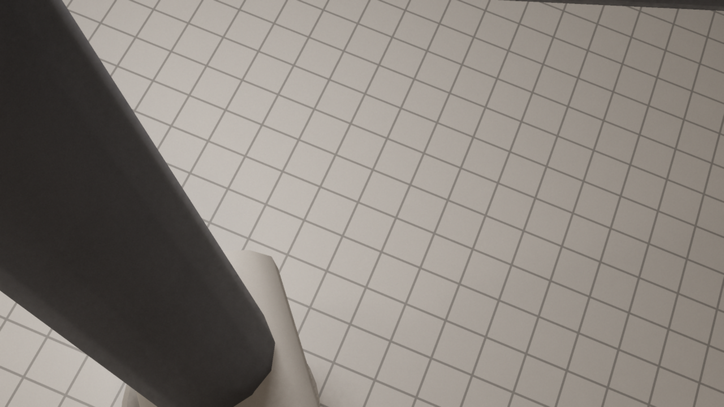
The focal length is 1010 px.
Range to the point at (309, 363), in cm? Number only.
77.1
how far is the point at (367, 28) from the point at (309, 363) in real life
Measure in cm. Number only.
32.2
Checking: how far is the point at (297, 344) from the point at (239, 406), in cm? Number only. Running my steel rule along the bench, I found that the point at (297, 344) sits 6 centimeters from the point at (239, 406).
6
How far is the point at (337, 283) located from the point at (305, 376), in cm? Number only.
18
